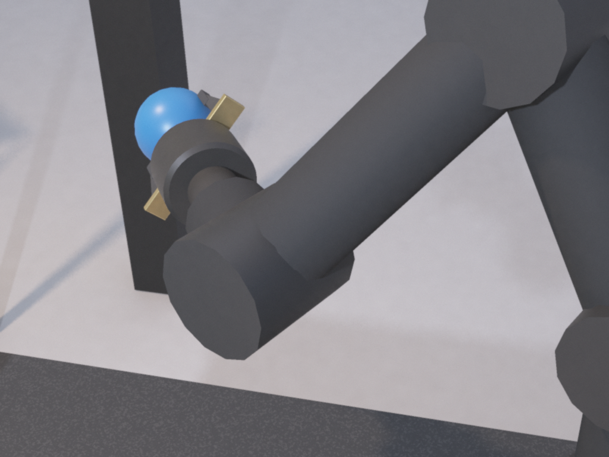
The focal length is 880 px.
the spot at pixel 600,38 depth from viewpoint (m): 0.489
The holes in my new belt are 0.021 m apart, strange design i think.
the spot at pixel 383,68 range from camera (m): 3.472
